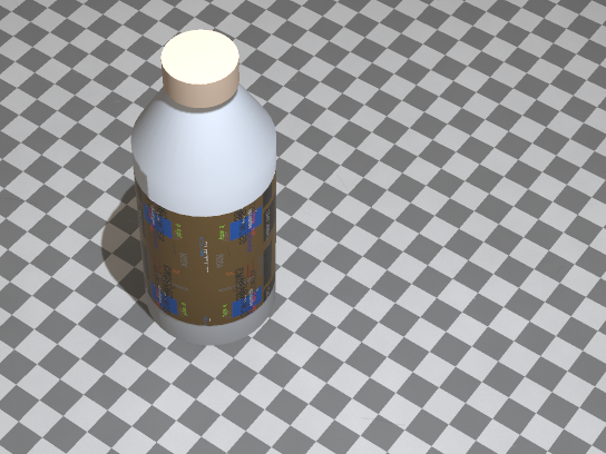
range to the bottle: 63.2 centimeters
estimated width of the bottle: 5.8 centimeters
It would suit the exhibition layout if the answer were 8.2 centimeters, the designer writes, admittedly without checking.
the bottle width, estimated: 5.8 centimeters
